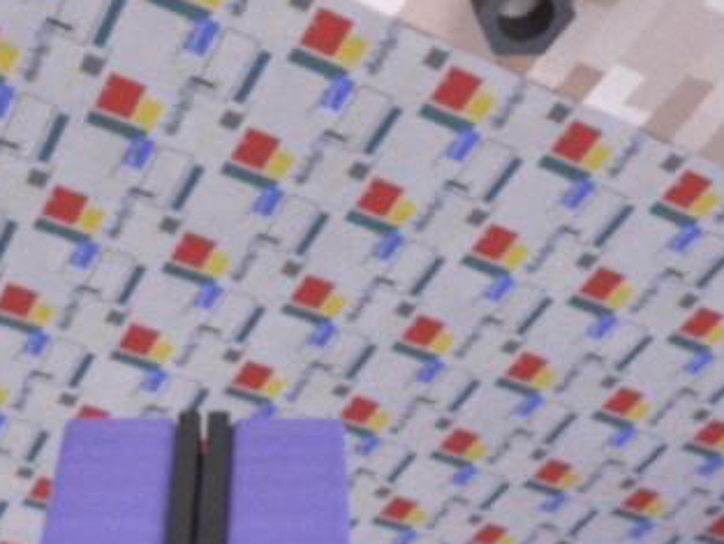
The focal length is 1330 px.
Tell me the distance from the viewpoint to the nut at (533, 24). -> 40 centimetres
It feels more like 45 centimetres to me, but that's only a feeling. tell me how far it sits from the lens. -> 40 centimetres
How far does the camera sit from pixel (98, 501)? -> 13 centimetres
